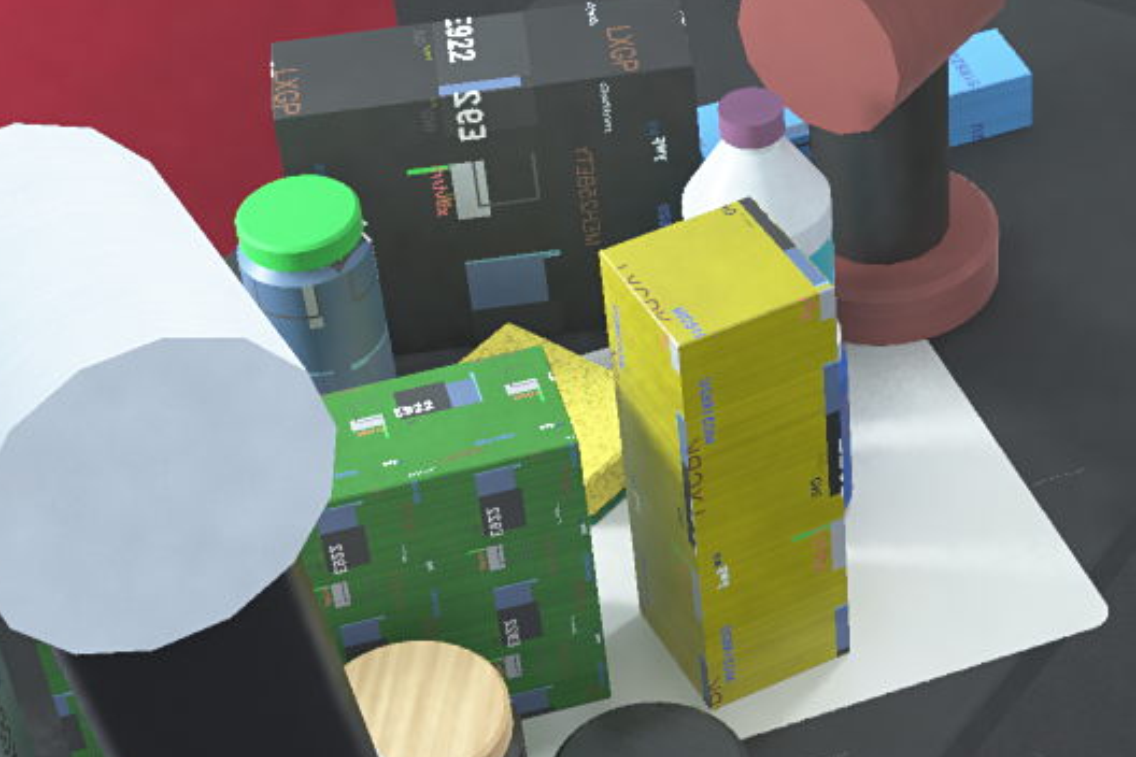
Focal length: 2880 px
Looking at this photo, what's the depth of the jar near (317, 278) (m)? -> 1.32m
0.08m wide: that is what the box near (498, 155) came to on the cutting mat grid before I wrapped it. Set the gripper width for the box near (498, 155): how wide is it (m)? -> 0.08m
